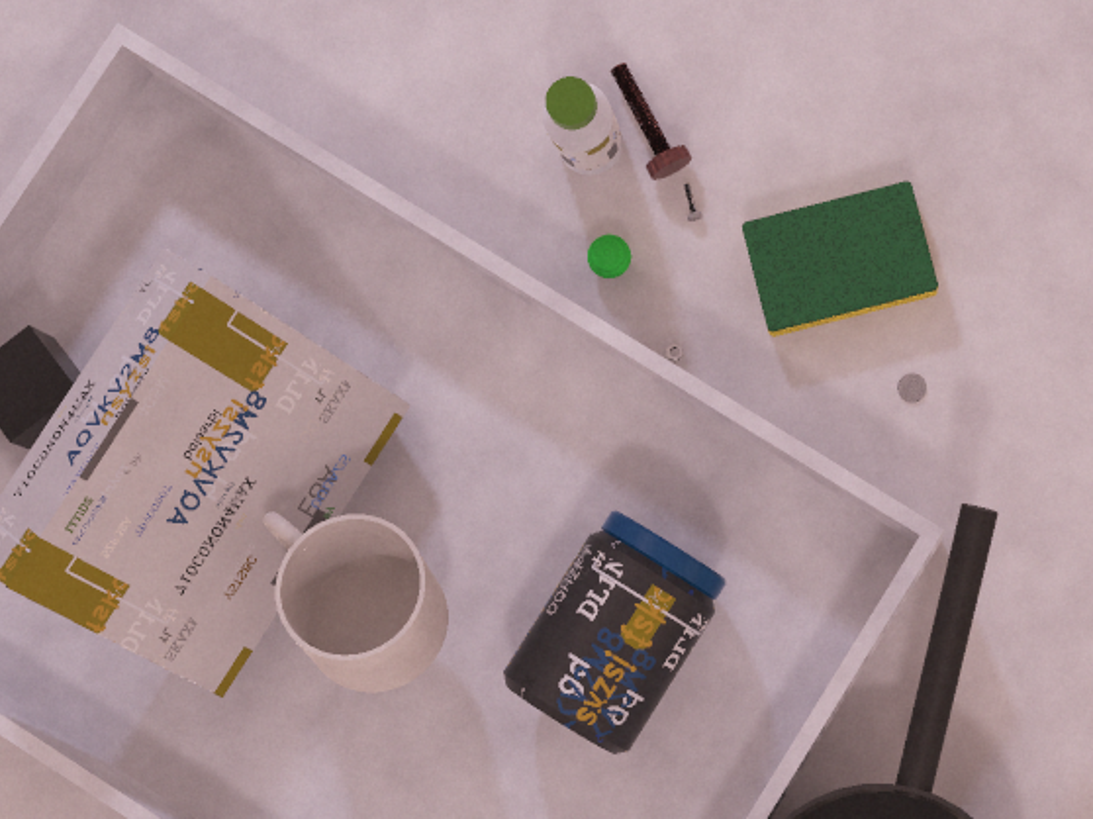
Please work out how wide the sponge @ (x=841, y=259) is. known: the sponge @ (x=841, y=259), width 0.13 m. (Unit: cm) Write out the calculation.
Physical size = 13.0 cm (your figure)
Answer: 13.0 cm
